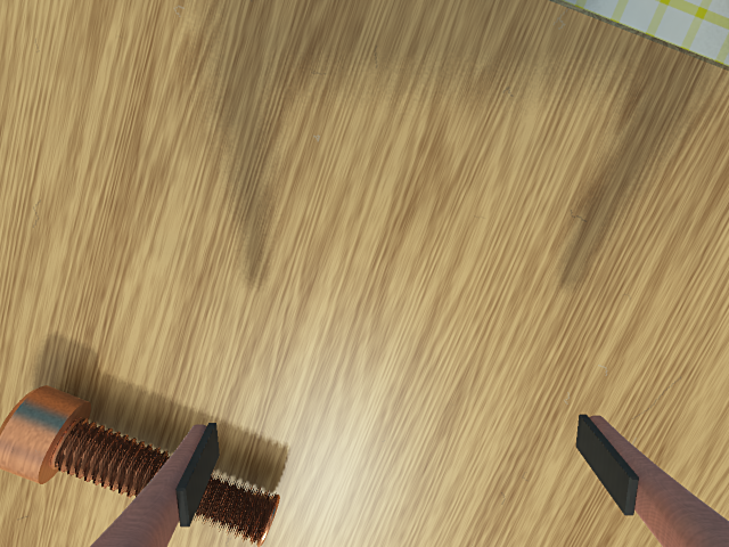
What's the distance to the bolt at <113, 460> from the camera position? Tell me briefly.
Close to 18.8 cm.
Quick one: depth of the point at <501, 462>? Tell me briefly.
Depth: 21 cm.
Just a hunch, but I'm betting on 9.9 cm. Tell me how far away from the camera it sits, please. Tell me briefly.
21 cm from the camera.
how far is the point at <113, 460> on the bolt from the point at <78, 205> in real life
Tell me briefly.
Approximately 9.2 cm.
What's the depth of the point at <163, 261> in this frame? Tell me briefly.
19.2 cm, roughly.
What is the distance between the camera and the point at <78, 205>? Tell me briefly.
About 18.8 cm.
